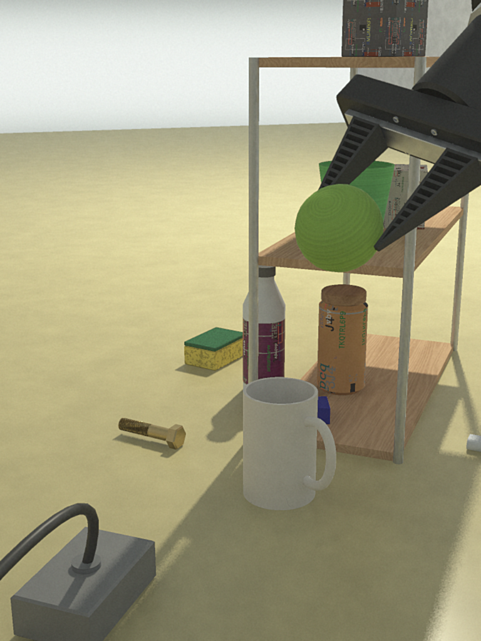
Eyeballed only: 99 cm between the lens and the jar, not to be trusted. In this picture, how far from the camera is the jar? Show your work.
True size ≈ 14.5 cm
Edge pixels: (340, 395), (344, 284)
Apparent size = √((344 − 340)² + (395 − 284)²) = 111 px
Focal length ≈ 860 px
Distance from the camera = focal length × true size / apparent size = 860 × 14.5 / 111 = 112.3 cm
